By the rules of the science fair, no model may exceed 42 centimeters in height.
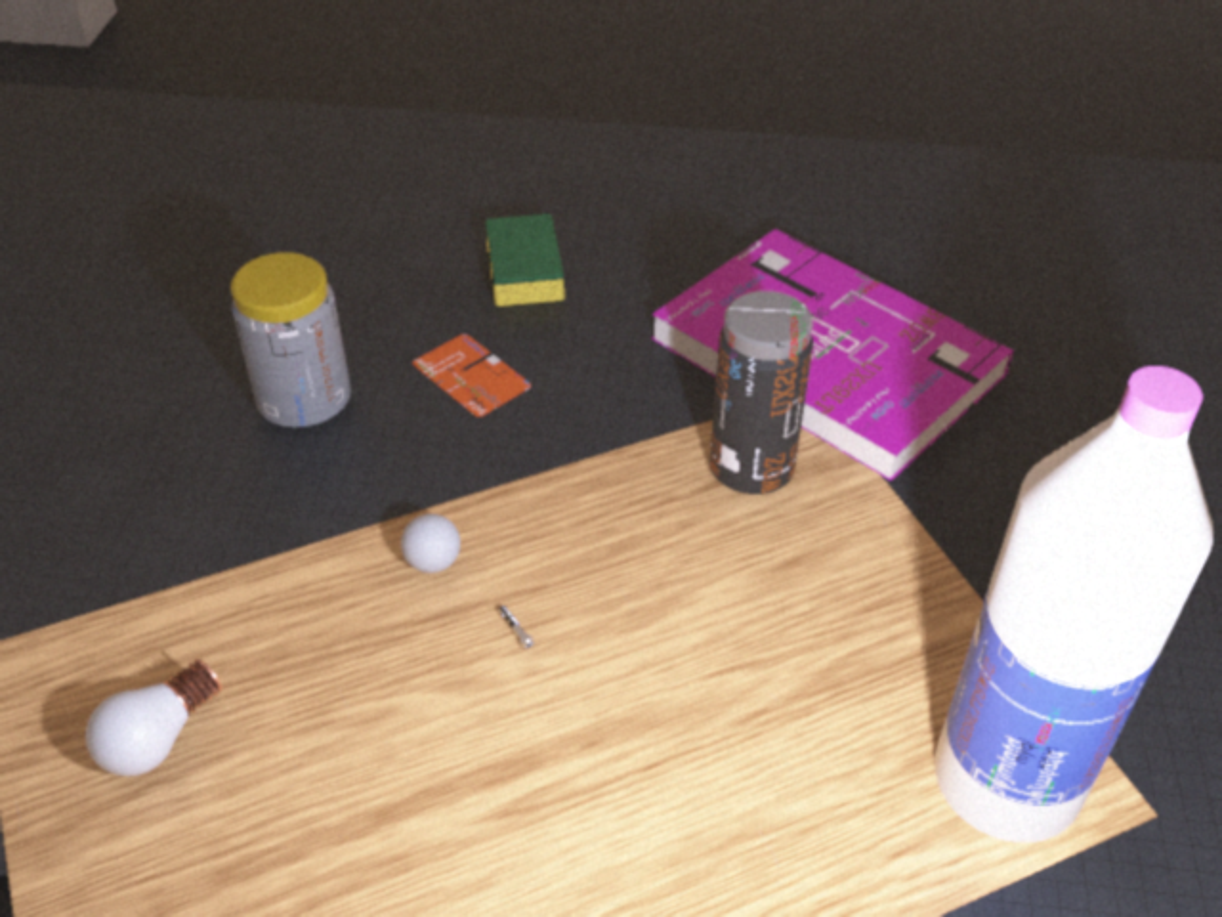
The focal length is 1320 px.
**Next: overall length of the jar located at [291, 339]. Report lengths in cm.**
Roughly 12.7 centimeters.

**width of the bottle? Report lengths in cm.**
Roughly 8.5 centimeters.

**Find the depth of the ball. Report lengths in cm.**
Roughly 87.1 centimeters.

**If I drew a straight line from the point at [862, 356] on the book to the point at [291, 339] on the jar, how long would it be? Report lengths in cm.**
Roughly 42.9 centimeters.

